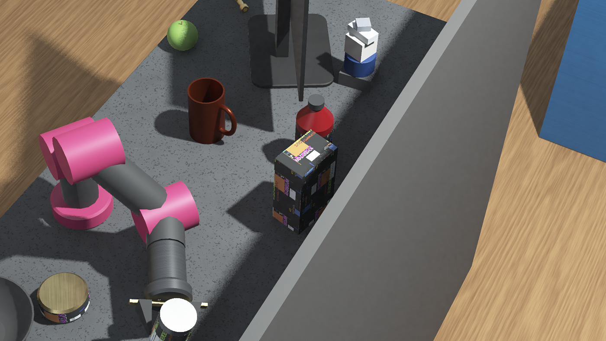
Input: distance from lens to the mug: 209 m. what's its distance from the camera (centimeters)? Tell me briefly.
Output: I think there's been a mix-up: it looks like 209 centimeters, not 209 m.
